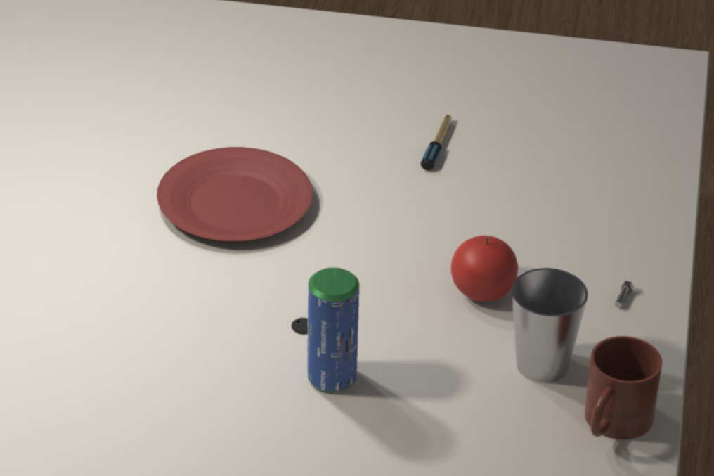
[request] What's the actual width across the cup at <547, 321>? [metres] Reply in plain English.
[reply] roughly 0.07 m
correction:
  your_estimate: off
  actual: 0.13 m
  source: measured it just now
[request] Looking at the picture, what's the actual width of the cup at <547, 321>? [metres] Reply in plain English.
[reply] It's 0.13 m, as stated.
